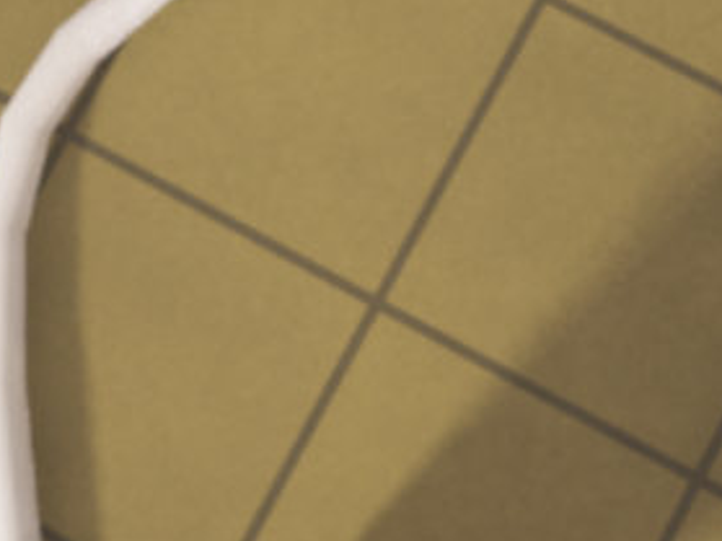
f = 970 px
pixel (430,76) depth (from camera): 4.4 inches
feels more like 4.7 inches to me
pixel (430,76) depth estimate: 4.4 inches
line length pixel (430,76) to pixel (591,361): 1.5 inches
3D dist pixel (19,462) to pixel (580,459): 2.4 inches
